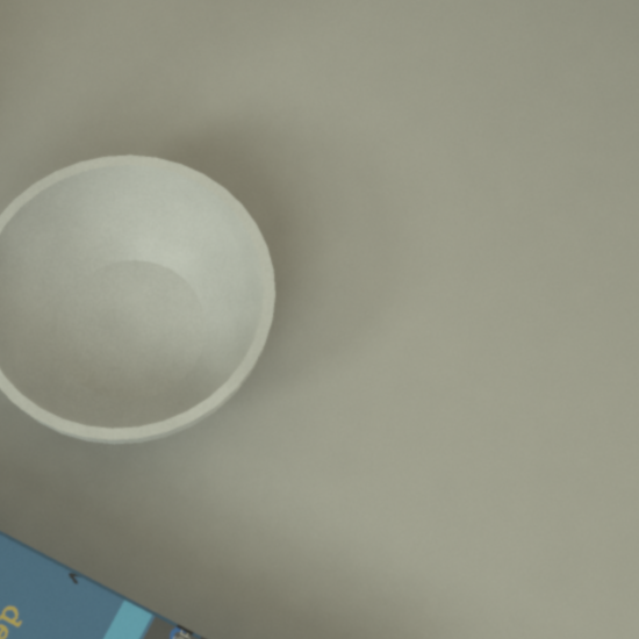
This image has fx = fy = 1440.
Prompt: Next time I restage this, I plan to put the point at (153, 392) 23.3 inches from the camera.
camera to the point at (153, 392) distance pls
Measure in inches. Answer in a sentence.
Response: The depth of the point at (153, 392) is 15.6 inches.

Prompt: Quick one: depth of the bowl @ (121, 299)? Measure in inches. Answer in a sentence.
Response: Seen from the camera, the bowl @ (121, 299) lies at a depth of 16 inches.

